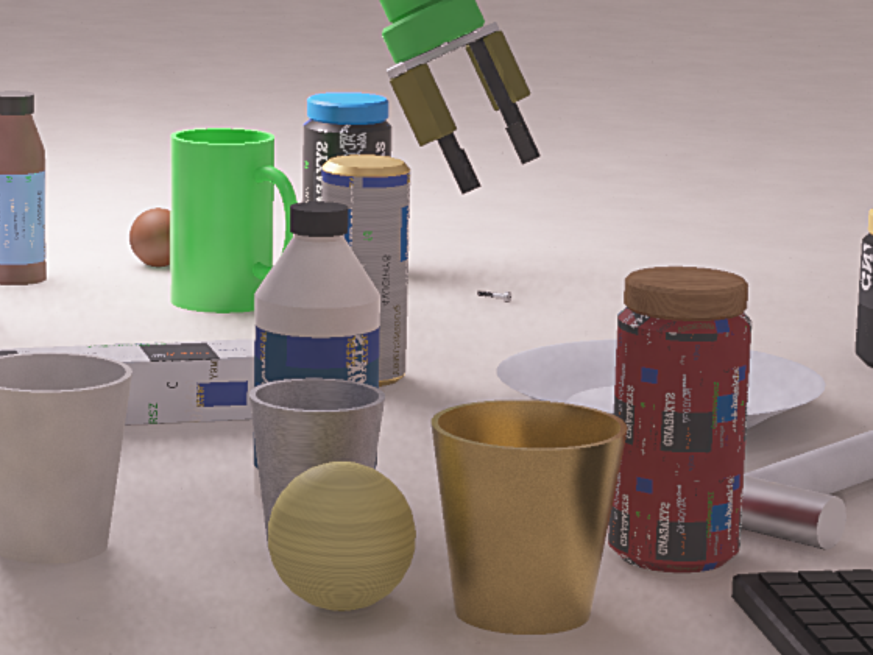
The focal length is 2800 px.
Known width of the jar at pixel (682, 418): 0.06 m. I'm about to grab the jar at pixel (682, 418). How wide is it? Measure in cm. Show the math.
Real size ≈ 6.0 cm (your figure)
There's nothing to calculate: the width is 6.0 cm.
